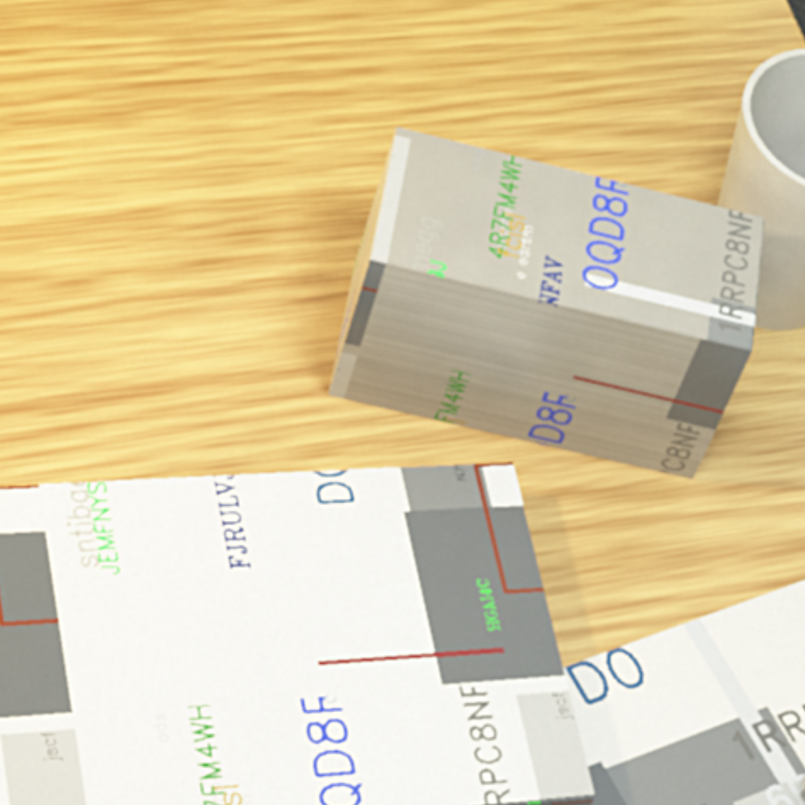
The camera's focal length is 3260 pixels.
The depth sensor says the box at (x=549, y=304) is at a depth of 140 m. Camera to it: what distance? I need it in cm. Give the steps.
140 m can't be right, so I'll go by the picture.
Actual size ≈ 11.6 cm
Endpoints: (521, 438), (586, 173)
Size in the image = √((586 − 521)² + (438 − 173)²) = 273 px
Depth = focal length × actual size ÷ size in the image = 3260 × 11.6 ÷ 273 = 138.5 cm
